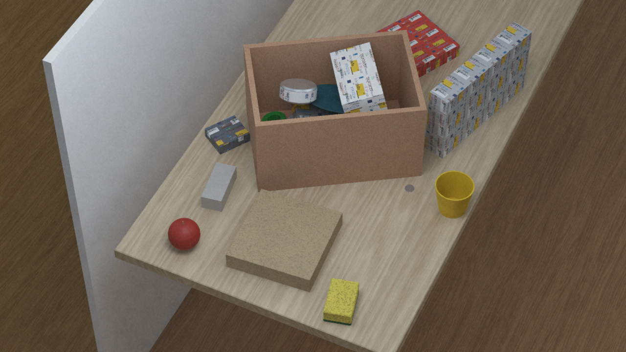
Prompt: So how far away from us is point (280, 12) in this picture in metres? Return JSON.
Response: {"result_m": 3.96}

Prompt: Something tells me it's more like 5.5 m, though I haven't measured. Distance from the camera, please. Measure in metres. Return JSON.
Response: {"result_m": 3.96}

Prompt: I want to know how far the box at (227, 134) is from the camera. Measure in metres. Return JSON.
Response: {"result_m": 3.46}

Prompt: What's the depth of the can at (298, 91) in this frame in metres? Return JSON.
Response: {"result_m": 3.32}

